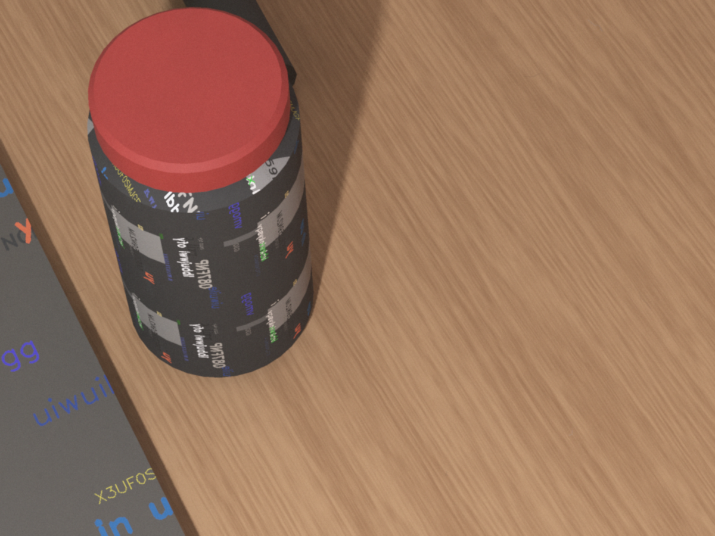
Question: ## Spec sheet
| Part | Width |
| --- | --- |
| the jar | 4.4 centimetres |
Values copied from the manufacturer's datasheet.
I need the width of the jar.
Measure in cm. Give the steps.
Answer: Actual size: about 4.4 cm (as stated)
Answer: 4.4 cm
